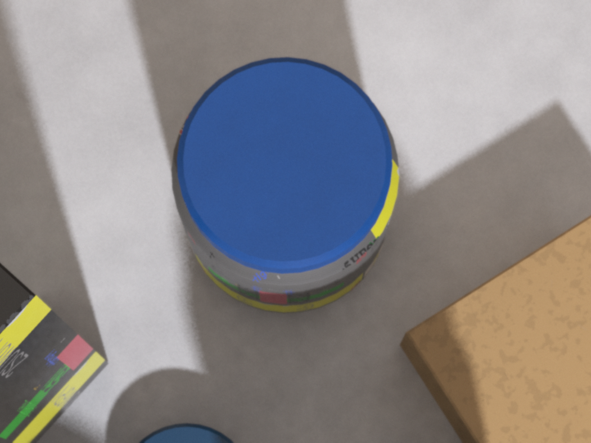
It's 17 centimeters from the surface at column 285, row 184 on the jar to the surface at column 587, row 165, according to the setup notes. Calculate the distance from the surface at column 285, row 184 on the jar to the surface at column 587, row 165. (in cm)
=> 17
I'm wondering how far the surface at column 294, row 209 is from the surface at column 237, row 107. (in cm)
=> 4.1
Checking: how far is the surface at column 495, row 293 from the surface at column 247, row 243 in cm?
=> 11.3
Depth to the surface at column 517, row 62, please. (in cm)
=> 83.2
